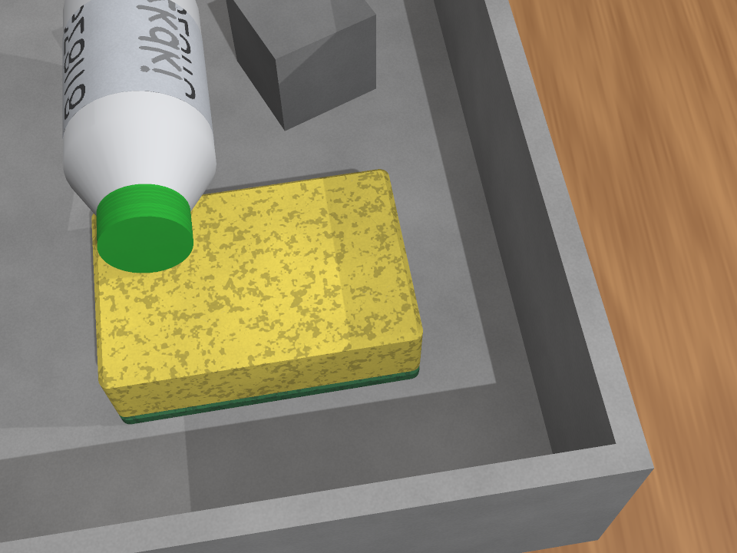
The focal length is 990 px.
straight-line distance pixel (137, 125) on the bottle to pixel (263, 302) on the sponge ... 7 centimeters
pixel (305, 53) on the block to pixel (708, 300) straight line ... 18 centimeters
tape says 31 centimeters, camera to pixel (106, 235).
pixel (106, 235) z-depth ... 31 centimeters
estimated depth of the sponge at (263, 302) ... 33 centimeters
